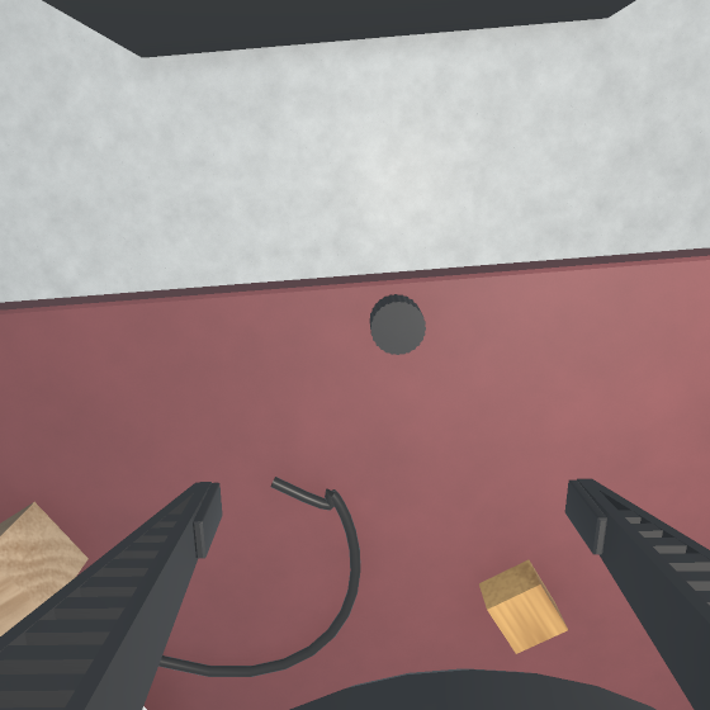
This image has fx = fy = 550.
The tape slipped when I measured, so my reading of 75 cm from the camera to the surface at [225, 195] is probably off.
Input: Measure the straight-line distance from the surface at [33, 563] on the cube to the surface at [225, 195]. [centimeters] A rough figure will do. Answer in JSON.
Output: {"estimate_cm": 99}
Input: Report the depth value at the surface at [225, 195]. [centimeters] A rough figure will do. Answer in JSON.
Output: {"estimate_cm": 118}
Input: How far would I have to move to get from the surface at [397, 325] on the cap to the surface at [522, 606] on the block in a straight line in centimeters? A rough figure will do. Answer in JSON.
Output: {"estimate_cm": 19}
